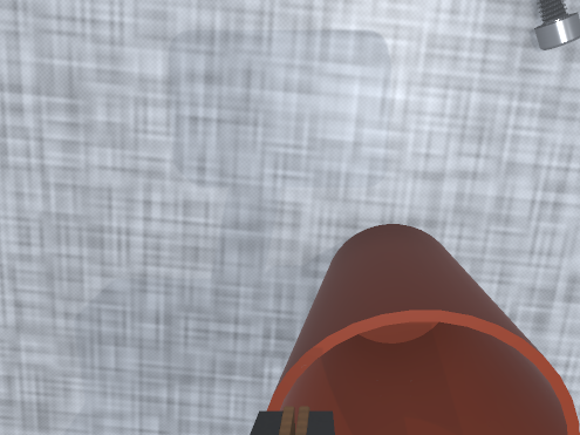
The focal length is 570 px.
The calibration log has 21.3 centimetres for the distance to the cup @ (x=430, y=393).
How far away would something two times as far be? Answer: 42.6 centimetres
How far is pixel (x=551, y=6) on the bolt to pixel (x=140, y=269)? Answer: around 19.3 centimetres
